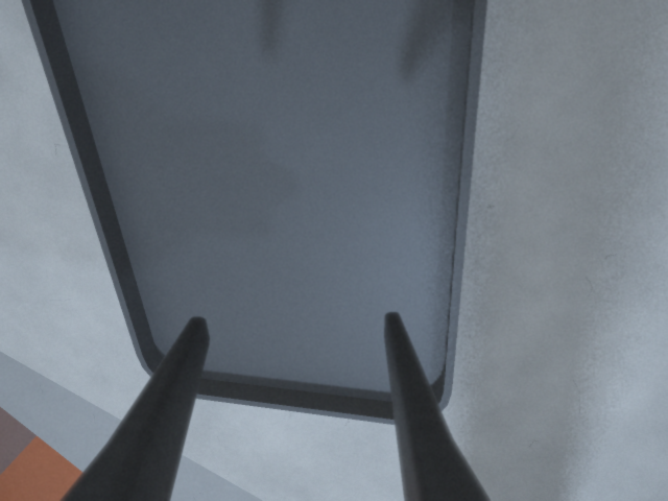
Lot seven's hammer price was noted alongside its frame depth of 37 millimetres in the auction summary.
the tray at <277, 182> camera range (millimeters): 184
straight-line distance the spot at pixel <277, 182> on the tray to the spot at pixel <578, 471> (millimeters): 197
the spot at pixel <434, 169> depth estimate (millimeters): 168
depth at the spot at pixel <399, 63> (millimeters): 154
